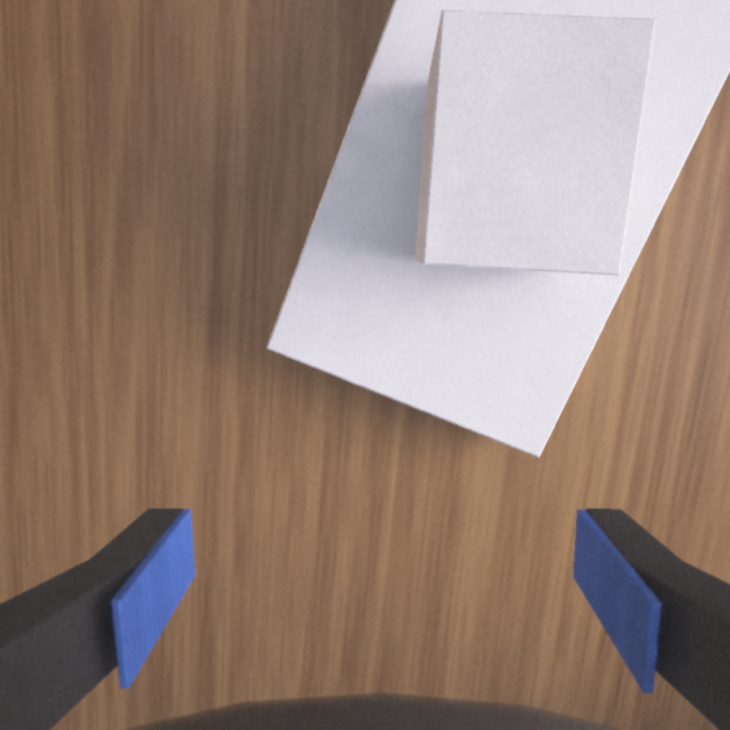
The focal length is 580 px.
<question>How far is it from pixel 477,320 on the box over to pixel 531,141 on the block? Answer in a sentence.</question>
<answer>The vector from pixel 477,320 on the box to pixel 531,141 on the block has a length of 7.1 centimetres.</answer>
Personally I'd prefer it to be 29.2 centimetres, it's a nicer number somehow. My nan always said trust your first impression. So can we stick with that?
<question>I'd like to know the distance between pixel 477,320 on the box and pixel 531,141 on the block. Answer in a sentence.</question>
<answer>As the crow flies, pixel 477,320 on the box to pixel 531,141 on the block is 7.1 centimetres.</answer>
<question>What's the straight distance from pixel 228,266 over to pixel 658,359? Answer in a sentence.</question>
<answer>The direct distance between pixel 228,266 and pixel 658,359 works out to 16.6 centimetres.</answer>
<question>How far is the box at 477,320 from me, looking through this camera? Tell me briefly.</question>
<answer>The depth of the box at 477,320 is 19 centimetres.</answer>
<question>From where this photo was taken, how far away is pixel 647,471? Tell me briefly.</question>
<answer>The depth of pixel 647,471 is 22.6 centimetres.</answer>
